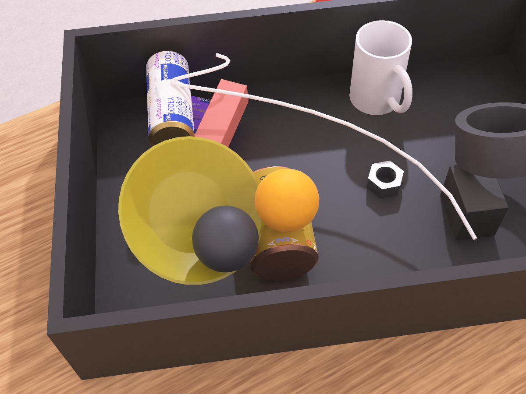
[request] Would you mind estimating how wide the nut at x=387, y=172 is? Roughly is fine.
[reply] About 4 centimeters
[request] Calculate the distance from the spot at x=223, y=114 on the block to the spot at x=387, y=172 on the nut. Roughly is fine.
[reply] About 21 centimeters
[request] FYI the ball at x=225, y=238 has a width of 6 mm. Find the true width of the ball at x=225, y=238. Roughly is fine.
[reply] I think there's been a mix-up: it looks like 6 centimeters, not 6 mm.
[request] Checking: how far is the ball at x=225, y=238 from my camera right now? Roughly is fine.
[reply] About 63 centimeters
